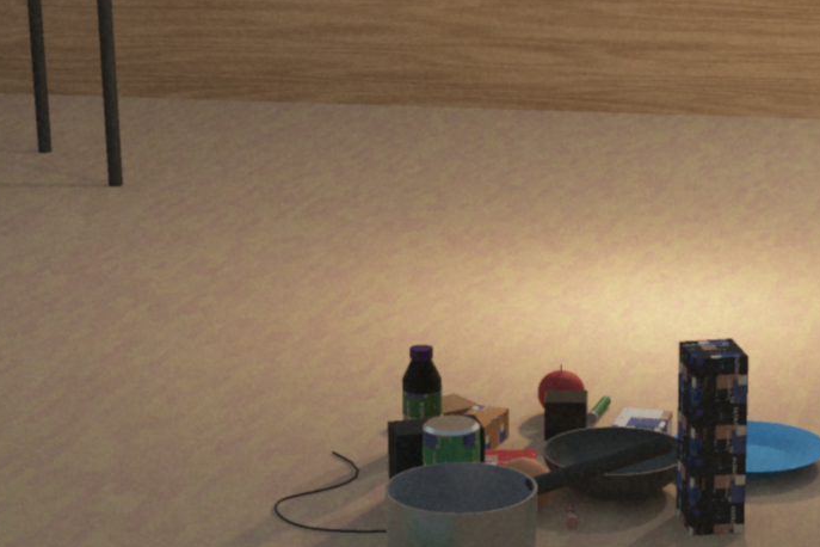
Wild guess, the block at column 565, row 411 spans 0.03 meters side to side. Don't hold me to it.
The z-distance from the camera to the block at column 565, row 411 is 3.04 meters.
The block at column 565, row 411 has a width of 0.05 meters.
